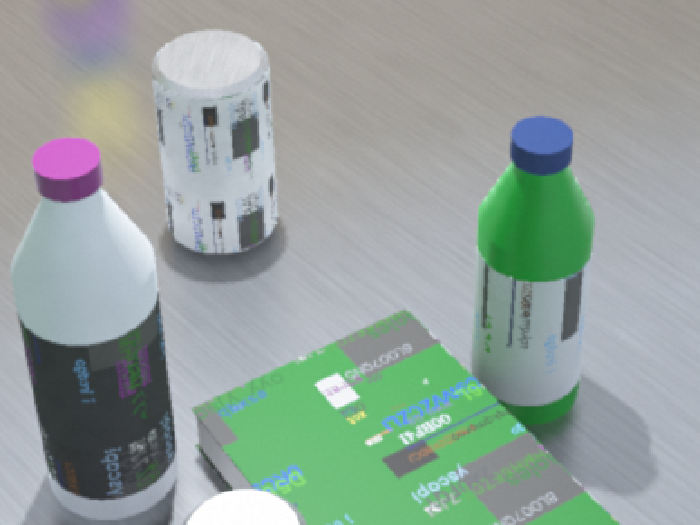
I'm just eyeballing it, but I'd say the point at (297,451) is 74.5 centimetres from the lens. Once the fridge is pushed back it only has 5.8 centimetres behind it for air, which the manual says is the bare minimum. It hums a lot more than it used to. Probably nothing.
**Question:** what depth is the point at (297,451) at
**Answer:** 84.1 centimetres

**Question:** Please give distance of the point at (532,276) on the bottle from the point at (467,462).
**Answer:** 9.9 centimetres

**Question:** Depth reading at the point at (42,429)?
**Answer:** 82.8 centimetres

